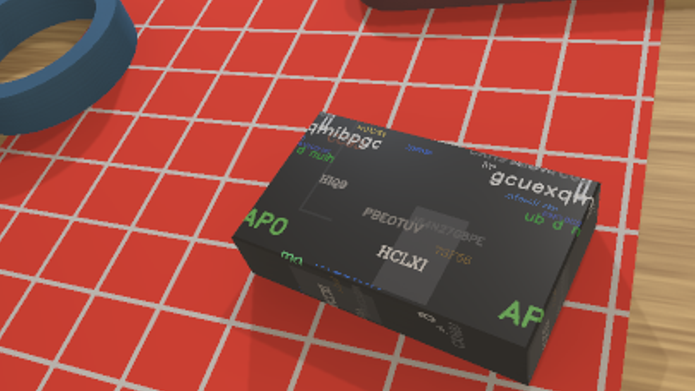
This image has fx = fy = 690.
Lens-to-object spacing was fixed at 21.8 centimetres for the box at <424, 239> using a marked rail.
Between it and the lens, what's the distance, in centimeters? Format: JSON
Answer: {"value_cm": 21.8}
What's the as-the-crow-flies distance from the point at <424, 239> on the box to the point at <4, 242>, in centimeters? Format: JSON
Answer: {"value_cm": 18.7}
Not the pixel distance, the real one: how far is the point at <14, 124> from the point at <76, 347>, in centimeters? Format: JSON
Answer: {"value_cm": 13.4}
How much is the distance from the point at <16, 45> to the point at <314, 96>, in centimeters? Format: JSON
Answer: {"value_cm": 19.3}
